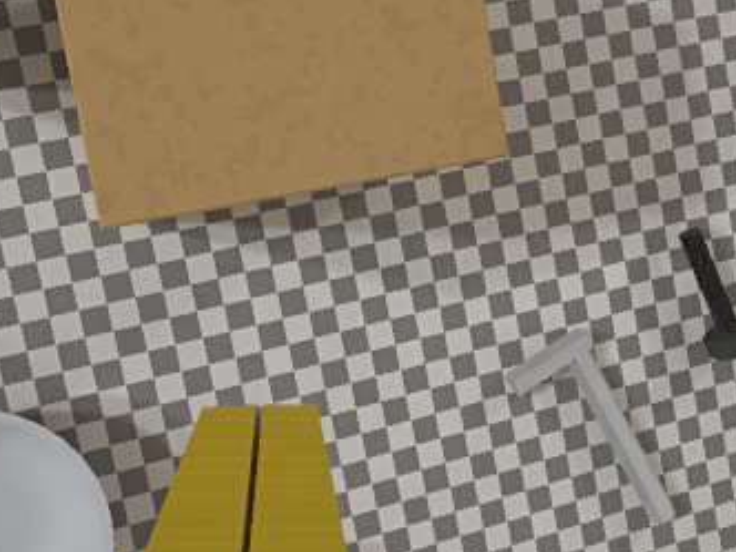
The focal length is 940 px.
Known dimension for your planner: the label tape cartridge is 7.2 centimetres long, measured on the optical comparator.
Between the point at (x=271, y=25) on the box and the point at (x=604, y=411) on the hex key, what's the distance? approx. 19.1 centimetres
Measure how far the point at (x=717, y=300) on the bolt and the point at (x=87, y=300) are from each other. approx. 21.3 centimetres
